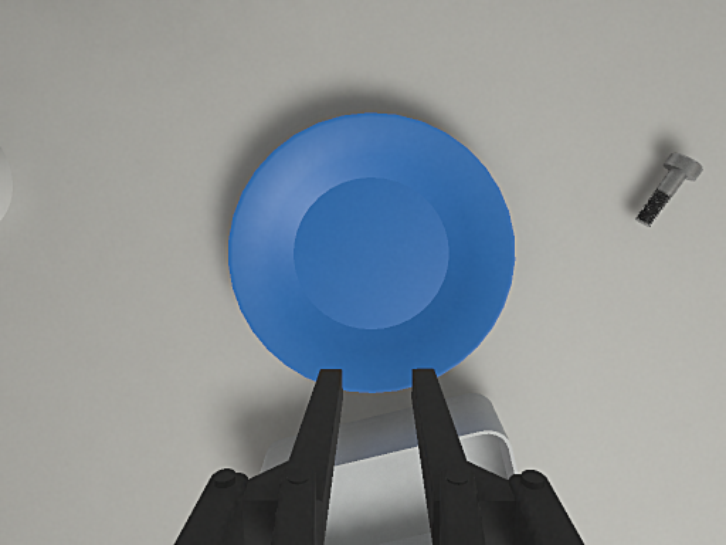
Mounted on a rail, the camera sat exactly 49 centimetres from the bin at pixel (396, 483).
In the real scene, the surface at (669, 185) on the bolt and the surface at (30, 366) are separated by 55 centimetres, point to point.
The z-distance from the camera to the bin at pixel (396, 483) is 49 centimetres.
